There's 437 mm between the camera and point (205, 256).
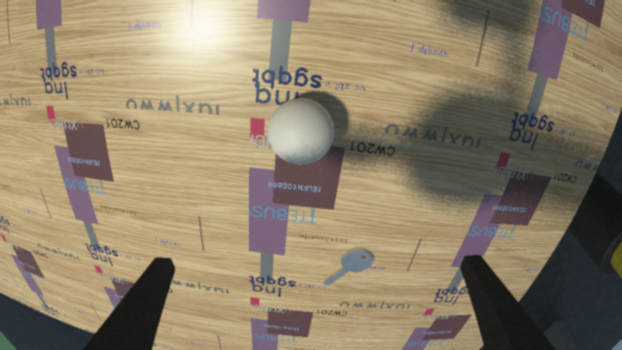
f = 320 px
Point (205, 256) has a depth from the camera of 437 mm.
